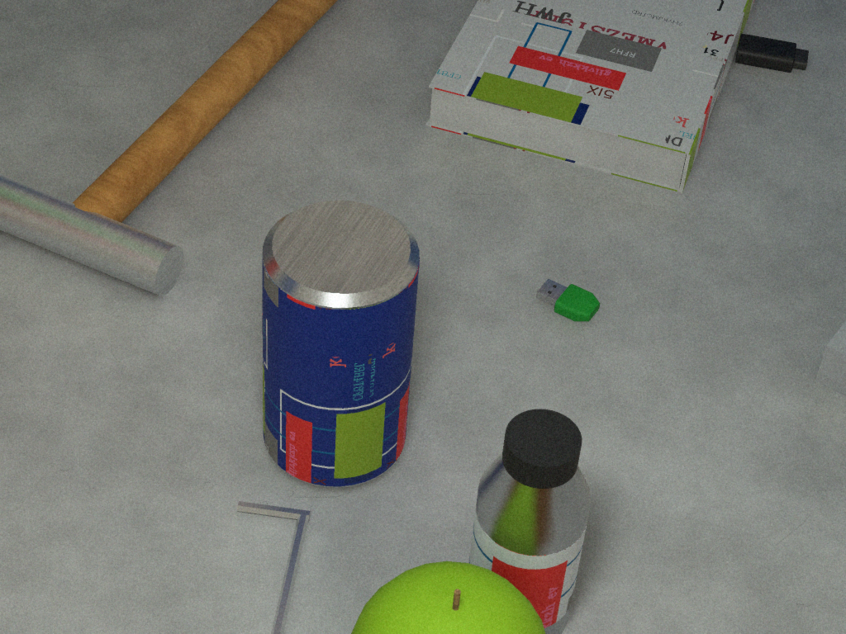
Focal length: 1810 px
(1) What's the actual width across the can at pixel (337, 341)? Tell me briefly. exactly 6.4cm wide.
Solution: It's 6.4cm, as stated.
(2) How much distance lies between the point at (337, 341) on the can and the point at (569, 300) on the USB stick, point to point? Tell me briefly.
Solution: Straight line: 19.1cm.
